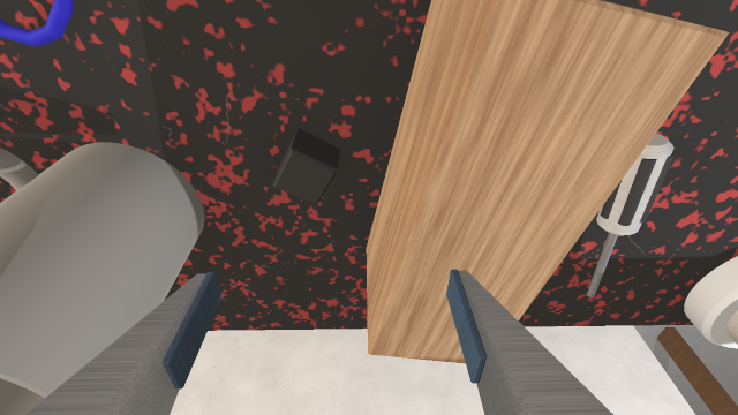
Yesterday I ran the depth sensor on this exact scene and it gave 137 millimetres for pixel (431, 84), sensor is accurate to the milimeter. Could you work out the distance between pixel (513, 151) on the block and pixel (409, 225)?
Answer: 46 millimetres
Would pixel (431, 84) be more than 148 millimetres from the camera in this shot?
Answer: no
